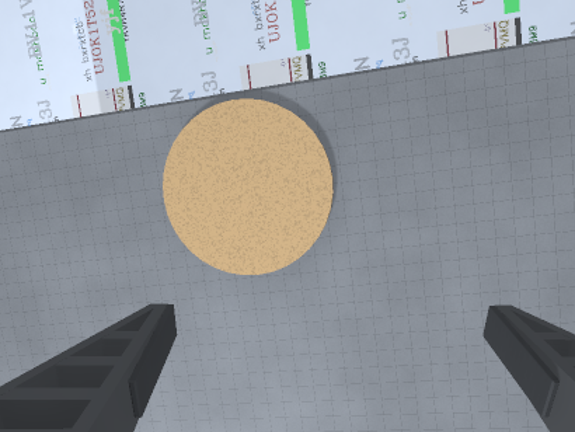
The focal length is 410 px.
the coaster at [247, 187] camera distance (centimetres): 21
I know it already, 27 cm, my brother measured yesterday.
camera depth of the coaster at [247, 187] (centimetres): 27
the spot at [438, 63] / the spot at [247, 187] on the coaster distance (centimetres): 14
